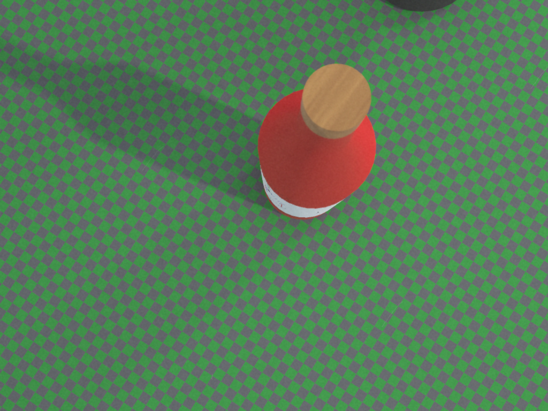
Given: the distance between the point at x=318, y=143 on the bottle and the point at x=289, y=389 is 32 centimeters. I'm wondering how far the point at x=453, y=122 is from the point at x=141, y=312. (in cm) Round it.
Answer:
35 centimeters.
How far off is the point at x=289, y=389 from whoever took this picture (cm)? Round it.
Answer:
52 centimeters.
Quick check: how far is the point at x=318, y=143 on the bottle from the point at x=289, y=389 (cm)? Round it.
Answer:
32 centimeters.
